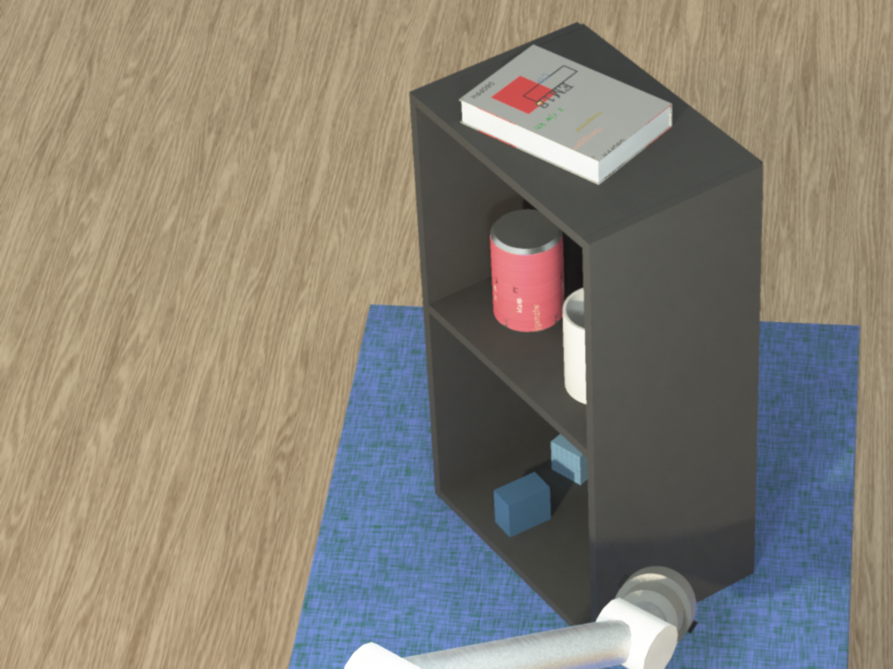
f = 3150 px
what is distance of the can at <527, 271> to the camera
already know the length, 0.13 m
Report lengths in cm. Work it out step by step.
Actual size ≈ 13.0 cm (from the question)
Opposite edges: (525, 209), (529, 332)
Size in pixels = √((529 − 525)² + (332 − 209)²) = 123 px
Distance = focal length × actual size / size in pixels = 3150 × 13.0 / 123 = 332.9 cm
